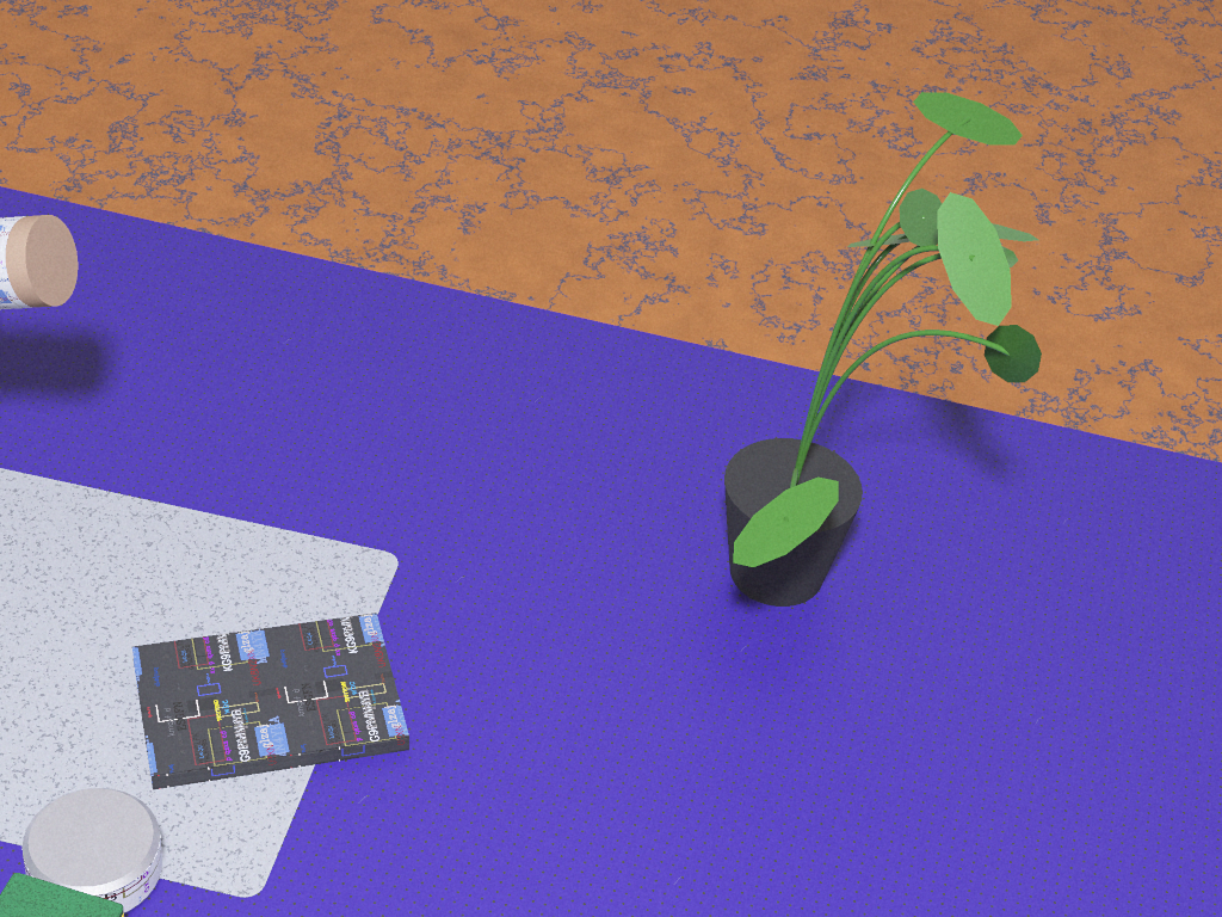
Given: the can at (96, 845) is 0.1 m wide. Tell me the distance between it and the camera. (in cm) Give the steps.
Physical size: about 10.0 cm (your figure)
Opposite edges: (33, 817), (161, 866)
Size in pixels = sqrt((161 - 33)^2 + (866 - 817)^2) = 137 px
Focal length: about 2140 px
Depth = focal length * physical size / size in pixels = 2140 * 10.0 / 137 = 156.2 cm
